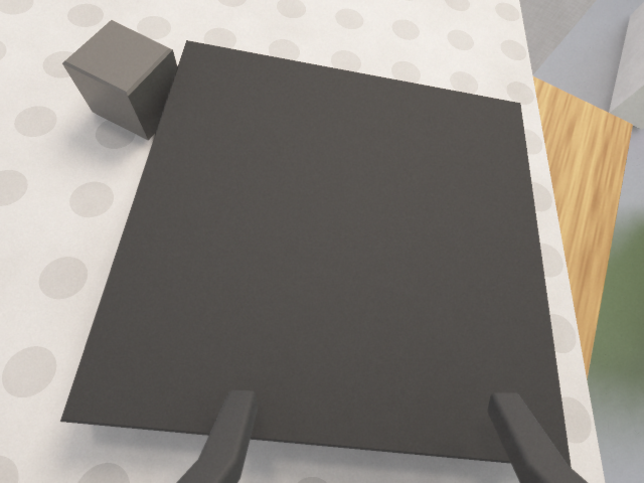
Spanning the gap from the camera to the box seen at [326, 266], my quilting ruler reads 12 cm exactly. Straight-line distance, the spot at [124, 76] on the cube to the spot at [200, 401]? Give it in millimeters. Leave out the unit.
109

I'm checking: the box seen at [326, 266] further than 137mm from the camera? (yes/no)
No

